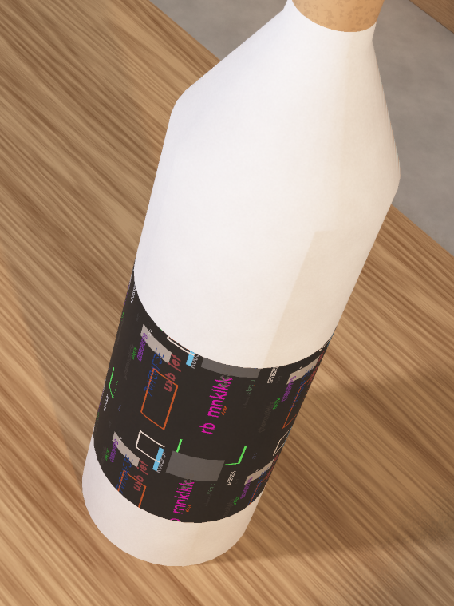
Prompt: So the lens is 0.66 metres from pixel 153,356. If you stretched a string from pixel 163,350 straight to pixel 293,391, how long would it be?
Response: 0.079 metres.

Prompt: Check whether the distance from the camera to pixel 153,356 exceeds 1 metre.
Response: No.

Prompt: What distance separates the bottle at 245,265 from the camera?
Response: 0.584 metres.

